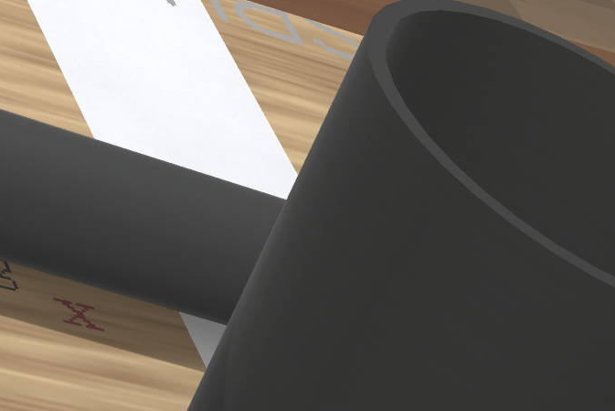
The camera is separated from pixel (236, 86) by 66.8 centimeters.
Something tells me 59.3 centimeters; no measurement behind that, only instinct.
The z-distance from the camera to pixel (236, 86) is 66.8 centimeters.
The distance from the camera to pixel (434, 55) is 47.2 centimeters.
